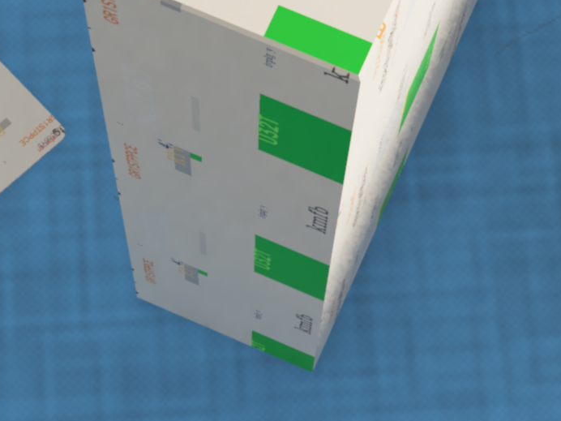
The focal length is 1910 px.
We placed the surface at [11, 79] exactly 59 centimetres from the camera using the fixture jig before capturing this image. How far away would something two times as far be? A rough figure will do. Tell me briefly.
Going by the figure you gave, it's 118 centimetres.
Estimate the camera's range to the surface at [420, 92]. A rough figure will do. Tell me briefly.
The scene depth at the surface at [420, 92] is 52 centimetres.
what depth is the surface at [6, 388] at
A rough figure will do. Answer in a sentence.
In camera coordinates, the surface at [6, 388] has a depth of 56 centimetres.
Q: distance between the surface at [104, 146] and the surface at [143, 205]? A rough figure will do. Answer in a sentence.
Going straight from the surface at [104, 146] to the surface at [143, 205] covers 11 centimetres.
